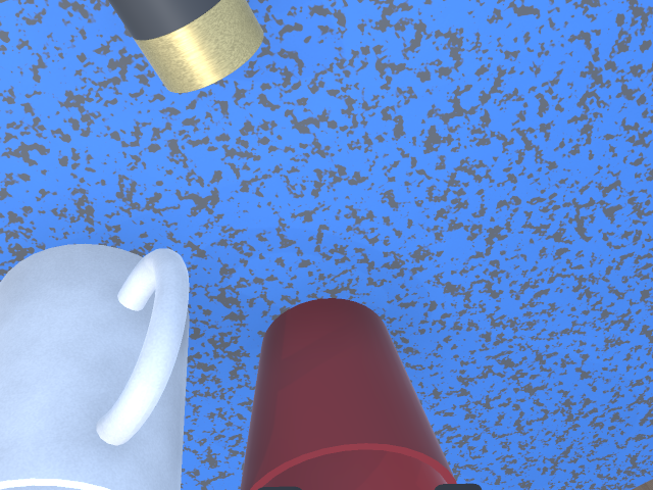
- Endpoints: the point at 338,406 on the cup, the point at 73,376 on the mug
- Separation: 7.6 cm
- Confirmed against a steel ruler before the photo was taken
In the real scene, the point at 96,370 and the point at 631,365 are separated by 21.9 cm, point to point.
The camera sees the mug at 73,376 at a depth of 22.1 cm.
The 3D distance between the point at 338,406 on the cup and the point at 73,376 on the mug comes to 7.6 cm.
